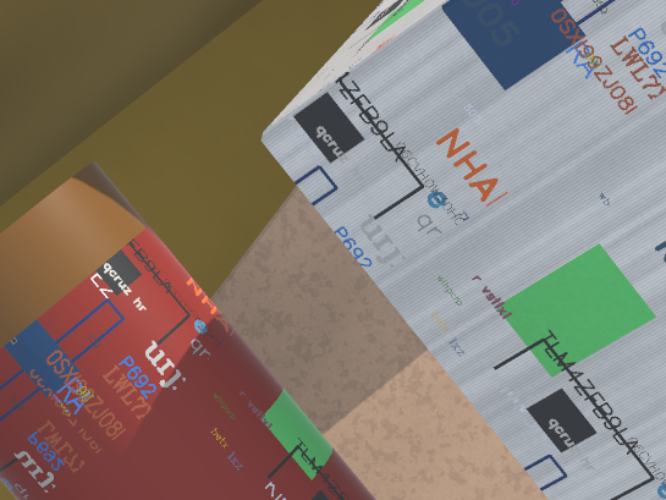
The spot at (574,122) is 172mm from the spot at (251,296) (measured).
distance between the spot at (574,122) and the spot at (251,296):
172mm
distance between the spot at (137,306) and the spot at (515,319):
97mm
